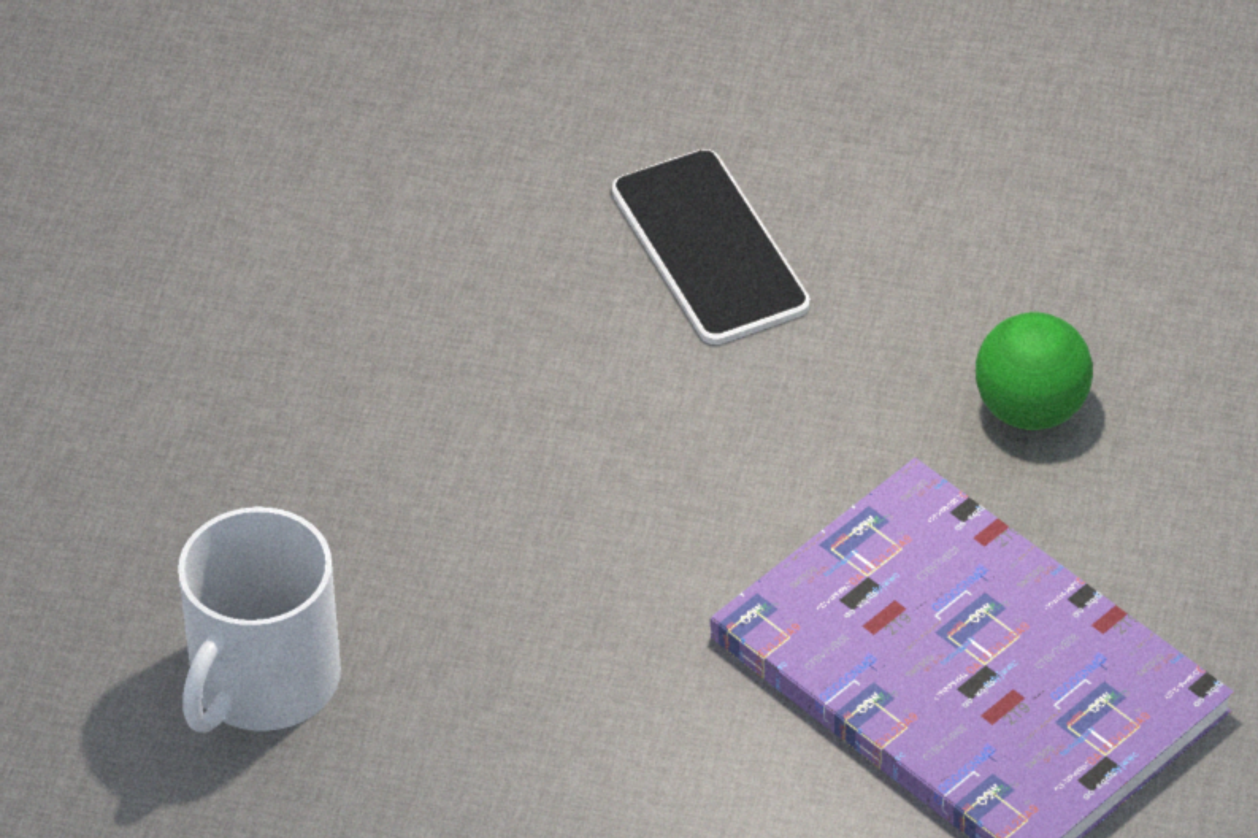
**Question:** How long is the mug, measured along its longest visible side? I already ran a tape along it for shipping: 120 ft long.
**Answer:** About 0.4 ft, going by the photo. Is 120 ft a typo?

